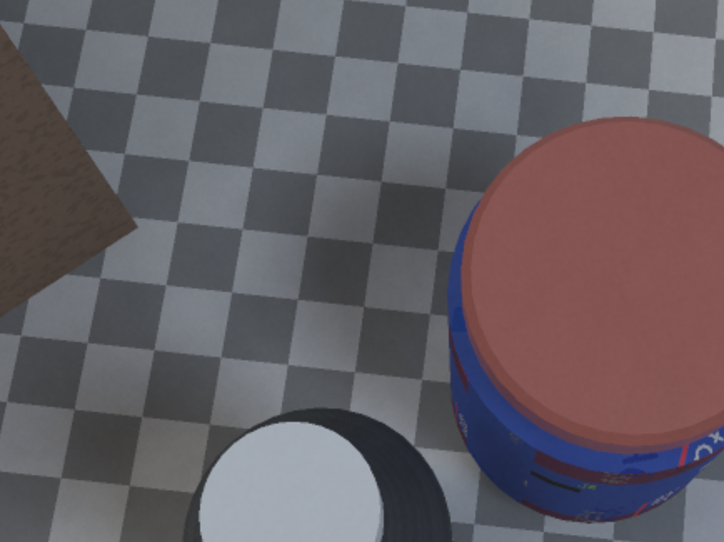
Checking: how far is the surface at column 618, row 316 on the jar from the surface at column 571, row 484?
5.6 centimeters
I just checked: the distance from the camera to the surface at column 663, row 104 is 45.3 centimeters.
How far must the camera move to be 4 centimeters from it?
41.3 centimeters
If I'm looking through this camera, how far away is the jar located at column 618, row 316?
31.3 centimeters
